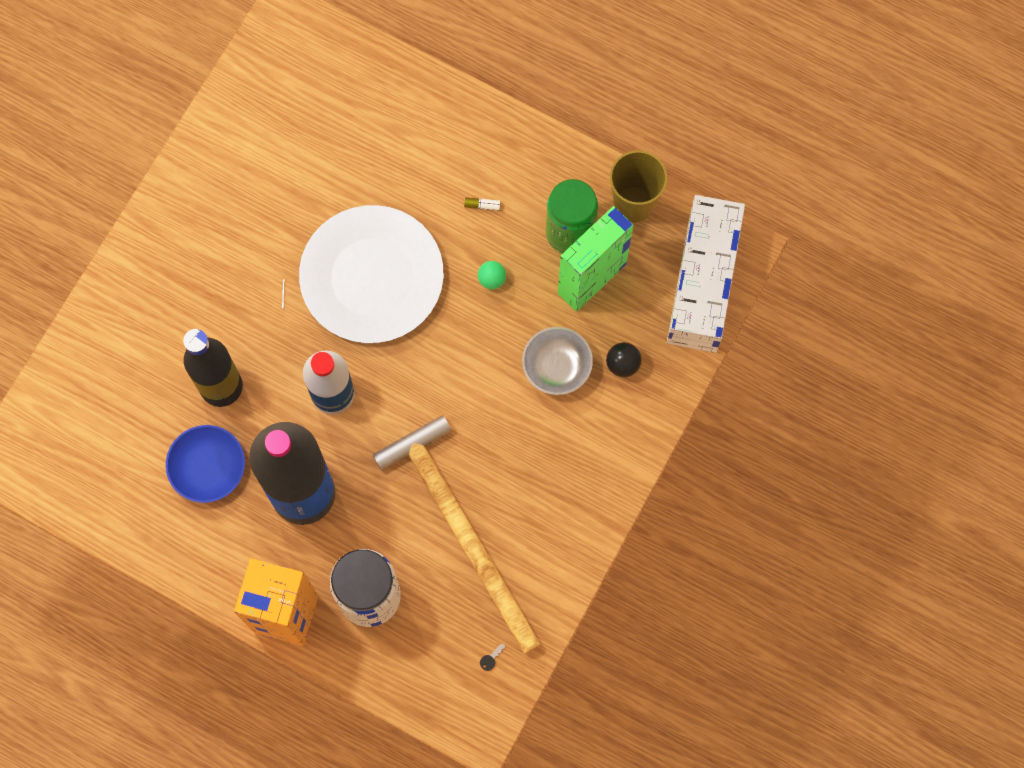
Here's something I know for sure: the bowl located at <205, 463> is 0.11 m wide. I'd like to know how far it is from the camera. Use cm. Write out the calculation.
Physical size = 11.0 cm (from the question)
Edge pixels: (169, 481), (240, 446)
Apparent size = sqrt((240 - 169)^2 + (481 - 446)^2) = 79 px
Focal length: about 1990 px
Distance = focal length * physical size / apparent size = 1990 * 11.0 / 79 = 277.1 cm
